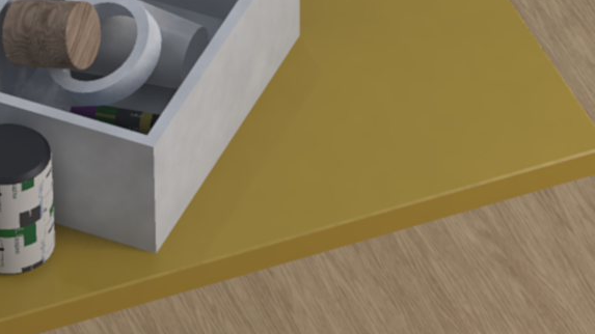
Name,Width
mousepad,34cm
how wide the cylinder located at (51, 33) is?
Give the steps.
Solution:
Distance ≈ 481.2 cm
Opposite edges: (49, 68), (53, 0)
Size in pixels = sqrt((53 - 49)^2 + (68 - 0)^2) = 68 px
Focal length ≈ 5740 px
Real size = distance * size in pixels / focal length = 481.2 * 68 / 5740 = 5.7 cm
